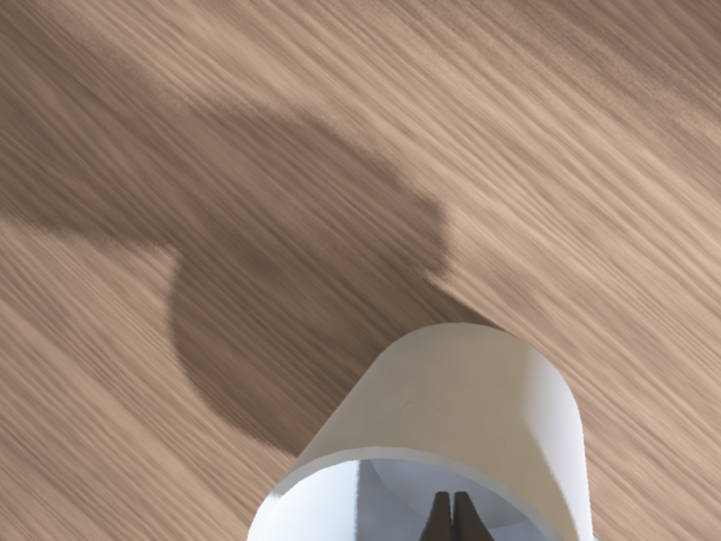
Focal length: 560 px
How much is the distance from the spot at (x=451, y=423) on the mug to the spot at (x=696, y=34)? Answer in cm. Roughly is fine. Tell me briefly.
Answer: approx 14cm
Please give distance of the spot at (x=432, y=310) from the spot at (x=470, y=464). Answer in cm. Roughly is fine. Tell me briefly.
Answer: Around 10cm, point to point.
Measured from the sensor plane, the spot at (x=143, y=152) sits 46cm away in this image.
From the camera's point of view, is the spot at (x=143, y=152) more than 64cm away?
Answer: no
